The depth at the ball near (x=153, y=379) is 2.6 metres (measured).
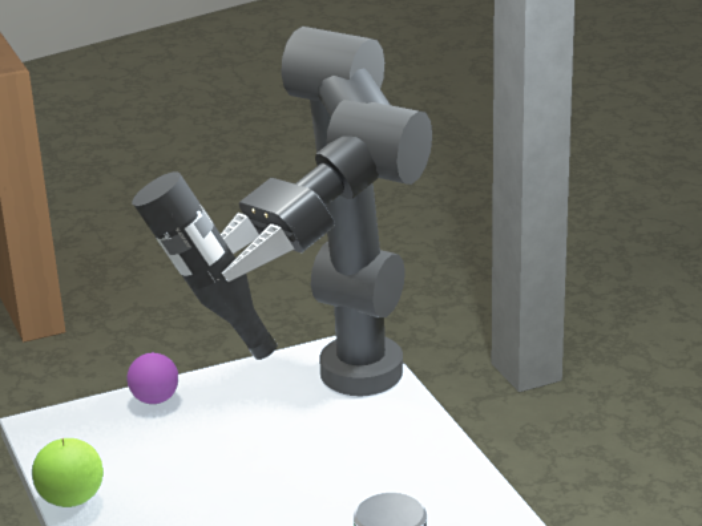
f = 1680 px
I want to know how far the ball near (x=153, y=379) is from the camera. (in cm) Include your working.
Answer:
Depth ≈ 260.0 cm (given)
There's nothing to calculate: the depth is 260.0 cm.
